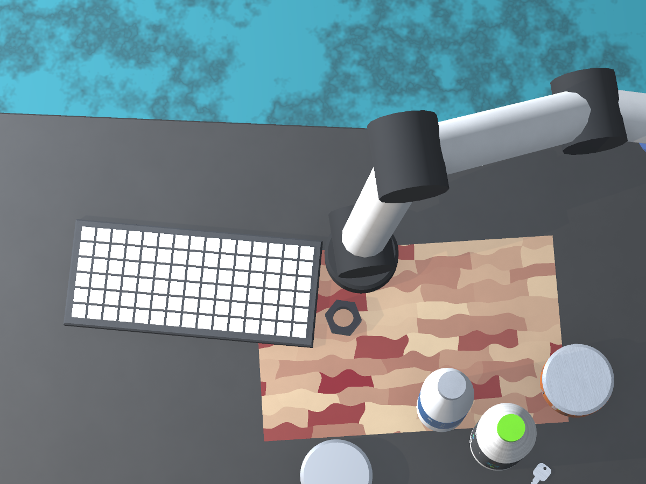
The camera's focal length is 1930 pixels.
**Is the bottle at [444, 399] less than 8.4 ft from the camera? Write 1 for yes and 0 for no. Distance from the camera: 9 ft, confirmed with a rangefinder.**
0

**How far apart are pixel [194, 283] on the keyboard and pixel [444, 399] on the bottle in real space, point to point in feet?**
1.6 ft

